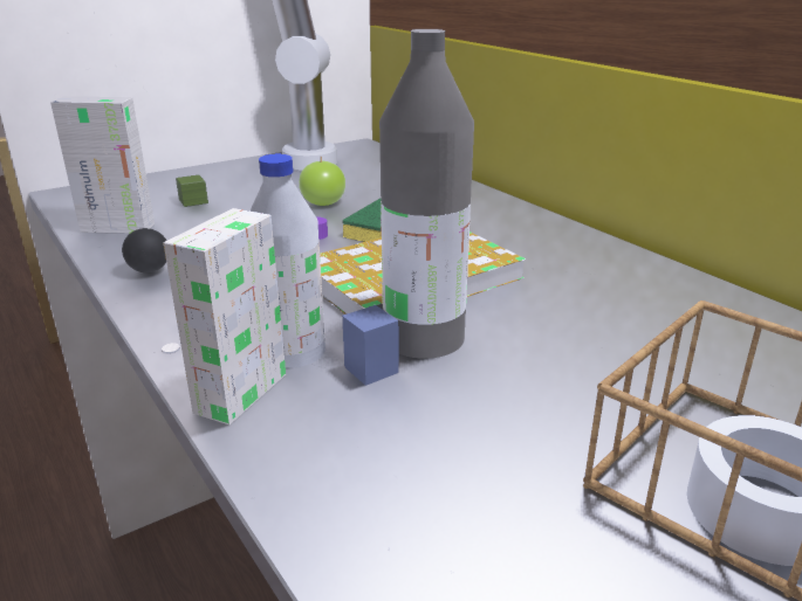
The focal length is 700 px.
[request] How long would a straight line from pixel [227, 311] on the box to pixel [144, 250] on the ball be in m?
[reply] 0.339 m
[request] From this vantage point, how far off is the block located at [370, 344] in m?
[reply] 0.653 m
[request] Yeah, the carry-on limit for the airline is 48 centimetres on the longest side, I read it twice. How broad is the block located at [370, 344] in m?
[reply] 0.053 m
